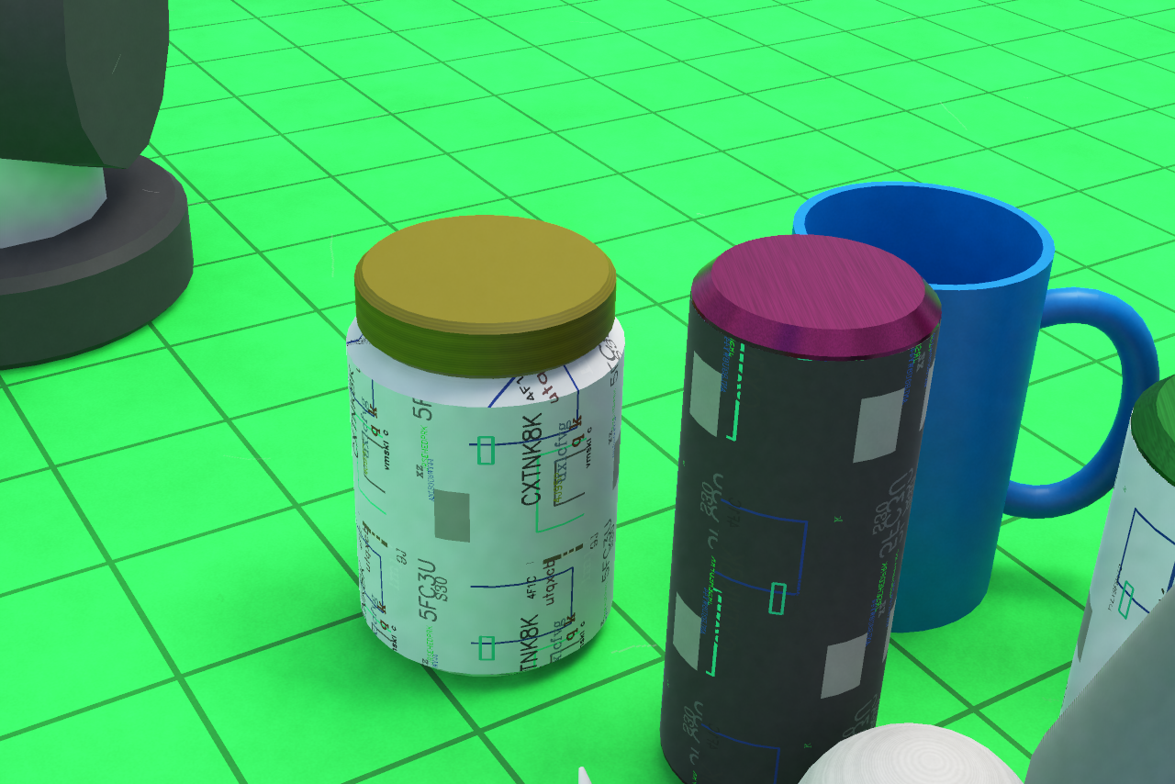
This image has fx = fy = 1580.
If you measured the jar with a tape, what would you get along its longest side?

121 millimeters

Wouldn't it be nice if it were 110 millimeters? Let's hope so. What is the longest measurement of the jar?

121 millimeters

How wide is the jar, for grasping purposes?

68 millimeters

